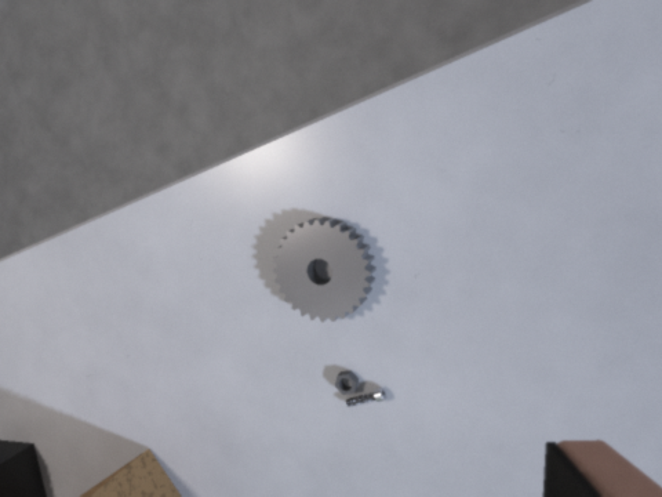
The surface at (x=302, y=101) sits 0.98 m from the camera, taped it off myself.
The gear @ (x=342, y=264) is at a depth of 0.234 m.
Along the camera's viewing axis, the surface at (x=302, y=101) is 0.98 m out.
